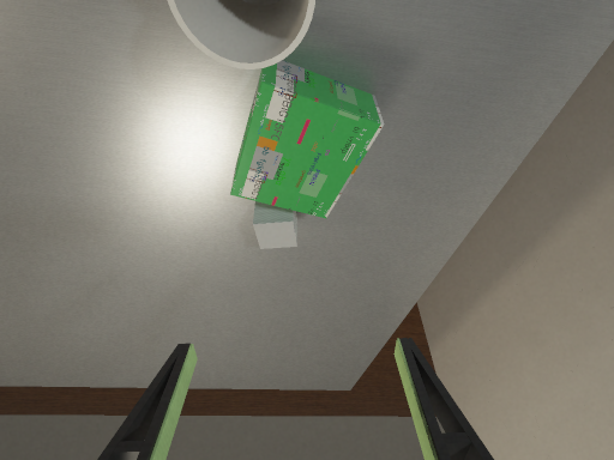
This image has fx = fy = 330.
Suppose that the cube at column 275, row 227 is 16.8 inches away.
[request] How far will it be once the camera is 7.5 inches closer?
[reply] 9.3 inches
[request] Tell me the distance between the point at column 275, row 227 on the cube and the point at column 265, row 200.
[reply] 2.1 inches
